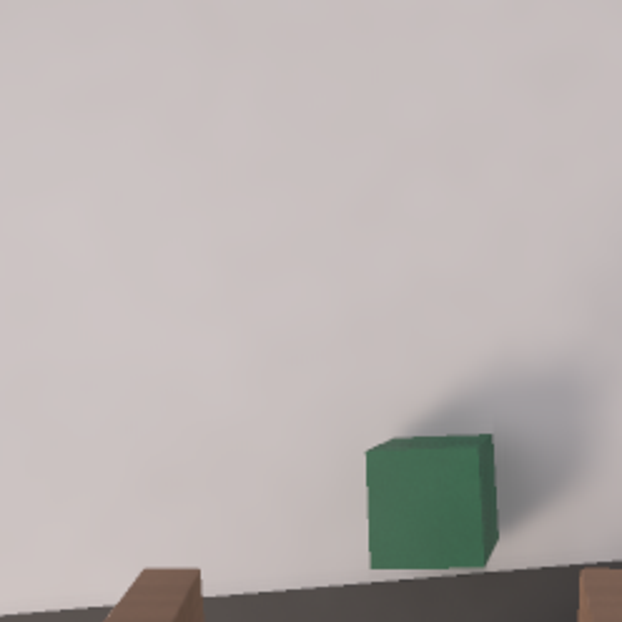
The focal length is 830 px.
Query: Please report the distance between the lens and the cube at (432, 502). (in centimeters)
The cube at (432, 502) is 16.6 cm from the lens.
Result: 16.6 cm.
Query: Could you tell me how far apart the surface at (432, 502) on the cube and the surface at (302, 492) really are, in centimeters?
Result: 4.2 cm.
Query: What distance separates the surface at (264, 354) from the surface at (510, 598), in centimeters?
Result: 7.8 cm.
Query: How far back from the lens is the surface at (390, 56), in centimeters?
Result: 19.6 cm.
